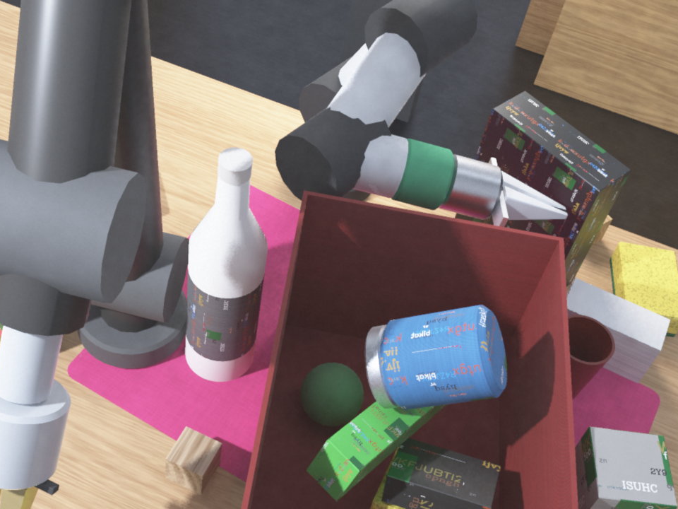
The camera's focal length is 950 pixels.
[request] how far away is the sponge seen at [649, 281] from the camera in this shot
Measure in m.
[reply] 1.174 m
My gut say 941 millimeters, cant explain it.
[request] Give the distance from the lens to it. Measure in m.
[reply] 1.174 m
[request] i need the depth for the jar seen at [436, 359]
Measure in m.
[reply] 0.802 m
